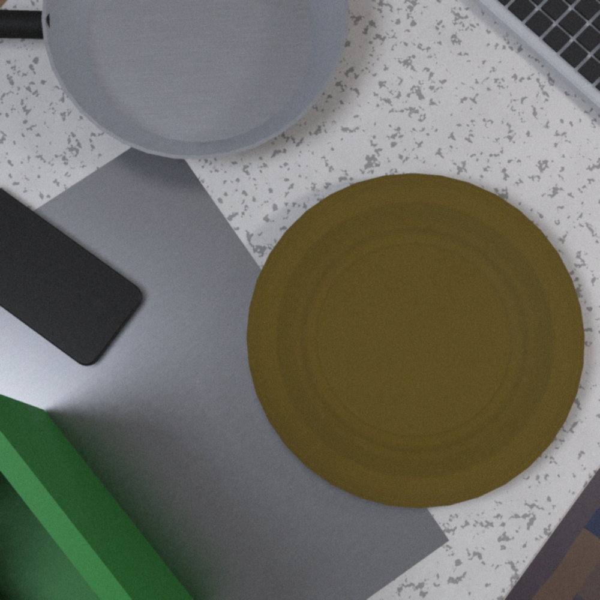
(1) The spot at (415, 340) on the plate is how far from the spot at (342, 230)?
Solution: 10.3 centimeters
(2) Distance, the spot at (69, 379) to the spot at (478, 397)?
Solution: 31.7 centimeters
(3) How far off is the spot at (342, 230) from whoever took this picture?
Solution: 89.4 centimeters
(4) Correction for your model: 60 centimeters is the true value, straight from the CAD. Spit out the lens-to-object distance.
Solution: 60 centimeters
